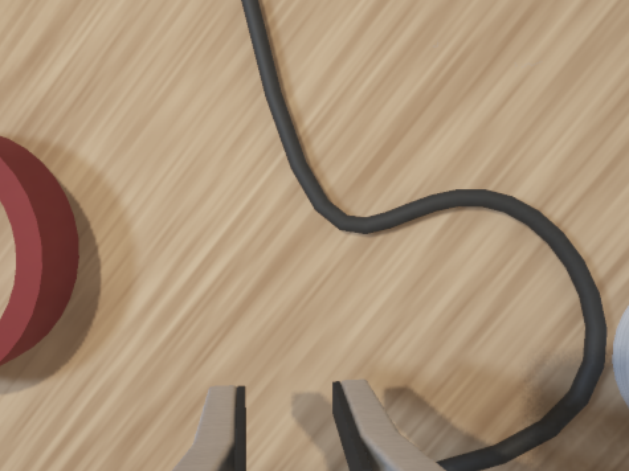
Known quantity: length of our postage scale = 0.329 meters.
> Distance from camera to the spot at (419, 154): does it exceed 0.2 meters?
nope
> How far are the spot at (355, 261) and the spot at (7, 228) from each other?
around 0.135 meters
